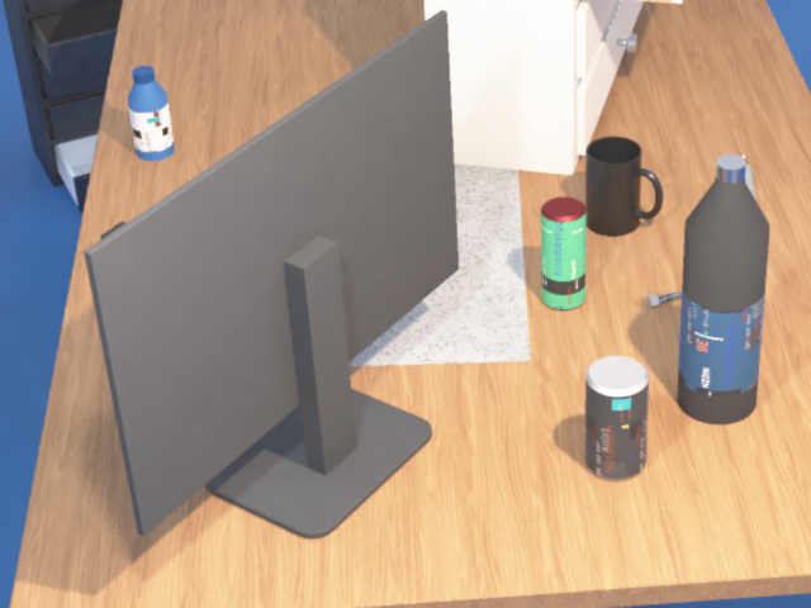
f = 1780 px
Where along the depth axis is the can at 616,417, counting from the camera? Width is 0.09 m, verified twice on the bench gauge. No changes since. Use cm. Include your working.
True span = 9.0 cm, as given
Opposite edges: (586, 417), (647, 418)
Span in the image = √((647 - 586)² + (418 - 417)²) = 61 px
Depth = focal length × true span / span in the image = 1780 × 9.0 / 61 = 262.6 cm
